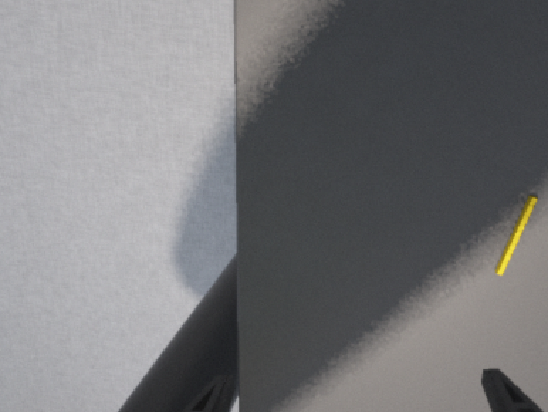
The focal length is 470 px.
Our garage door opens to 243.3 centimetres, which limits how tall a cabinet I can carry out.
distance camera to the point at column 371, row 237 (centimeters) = 29.4
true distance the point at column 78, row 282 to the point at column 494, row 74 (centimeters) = 107.7
